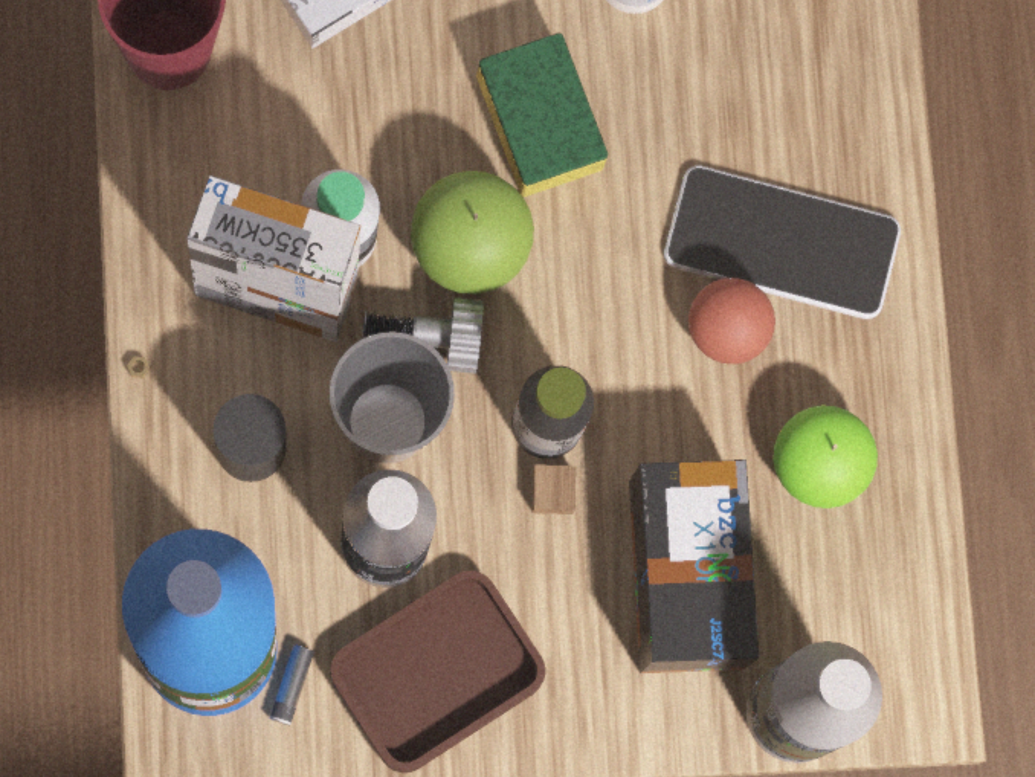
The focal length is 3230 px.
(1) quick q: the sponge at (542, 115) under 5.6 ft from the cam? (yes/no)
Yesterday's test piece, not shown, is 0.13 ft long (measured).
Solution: No.
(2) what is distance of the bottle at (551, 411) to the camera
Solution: 6.5 ft.
